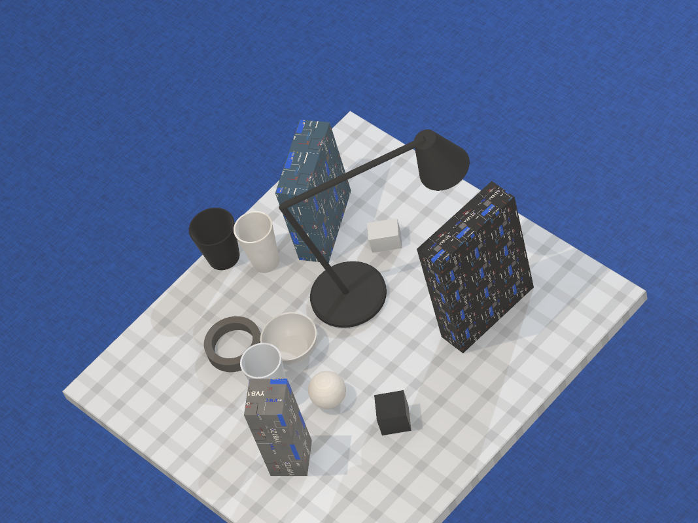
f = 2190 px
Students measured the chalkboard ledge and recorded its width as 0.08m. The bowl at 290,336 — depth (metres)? 3.96
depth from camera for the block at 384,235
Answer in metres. 4.01
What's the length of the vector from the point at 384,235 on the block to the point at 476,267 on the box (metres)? 0.31
